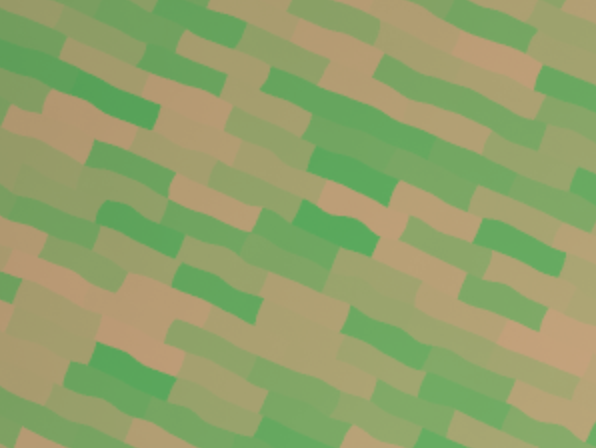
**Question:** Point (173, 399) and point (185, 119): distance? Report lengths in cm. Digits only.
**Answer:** 8.7

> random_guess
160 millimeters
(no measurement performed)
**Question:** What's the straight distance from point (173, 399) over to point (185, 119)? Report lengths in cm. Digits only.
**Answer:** 8.7

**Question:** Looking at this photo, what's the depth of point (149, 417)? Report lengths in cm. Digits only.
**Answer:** 32.4

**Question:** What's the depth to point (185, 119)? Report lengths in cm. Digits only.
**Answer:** 32.6

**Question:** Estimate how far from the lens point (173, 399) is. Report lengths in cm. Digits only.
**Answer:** 32.3

